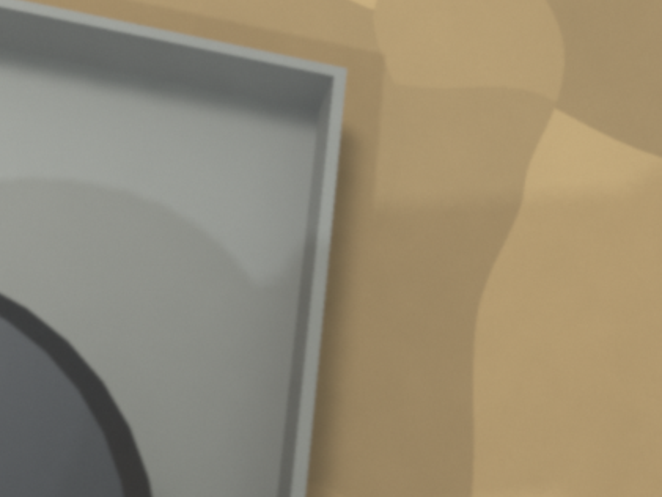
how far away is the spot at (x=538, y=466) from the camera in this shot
About 18.1 centimetres.
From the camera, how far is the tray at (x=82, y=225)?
Around 17.5 centimetres.
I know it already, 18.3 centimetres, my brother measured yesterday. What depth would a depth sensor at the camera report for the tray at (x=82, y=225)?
From what you told me, 18.3 centimetres.
